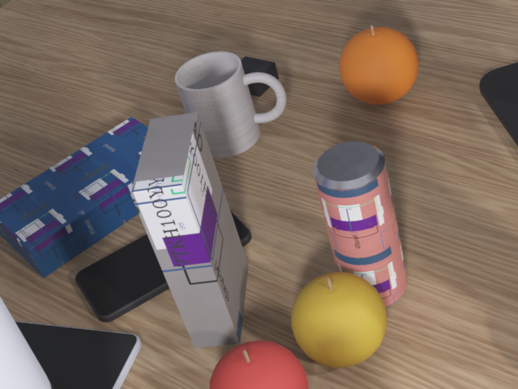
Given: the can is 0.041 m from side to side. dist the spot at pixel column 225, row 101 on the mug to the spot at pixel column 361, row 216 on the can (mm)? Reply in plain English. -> The segment joining the spot at pixel column 225, row 101 on the mug and the spot at pixel column 361, row 216 on the can has a length of 213mm.
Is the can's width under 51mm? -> yes
